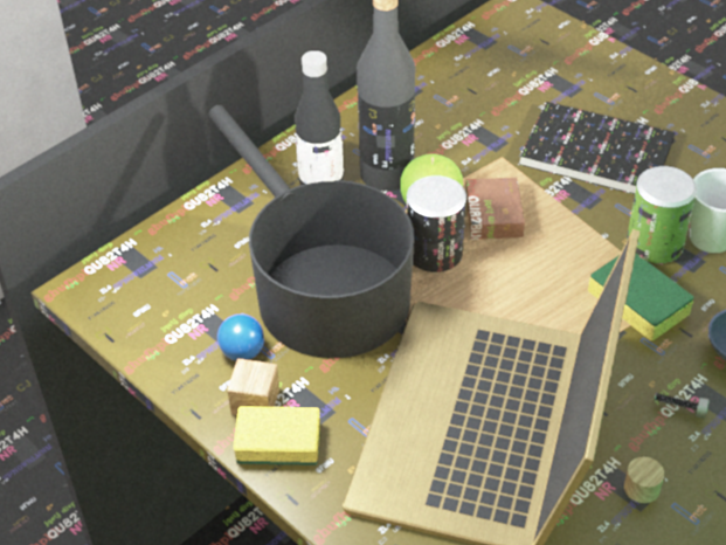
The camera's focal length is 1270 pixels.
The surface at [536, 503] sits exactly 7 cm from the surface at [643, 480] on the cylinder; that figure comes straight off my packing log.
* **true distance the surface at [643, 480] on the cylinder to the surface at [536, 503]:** 7 cm
